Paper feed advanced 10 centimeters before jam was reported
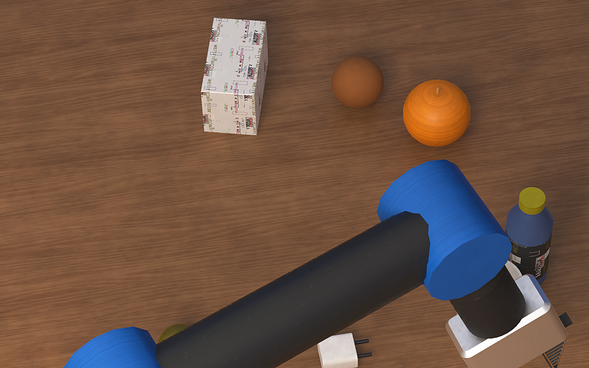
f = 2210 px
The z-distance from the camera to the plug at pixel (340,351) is 257 centimeters.
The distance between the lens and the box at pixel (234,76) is 275 centimeters.
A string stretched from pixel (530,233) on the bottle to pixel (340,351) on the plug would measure 26 centimeters.
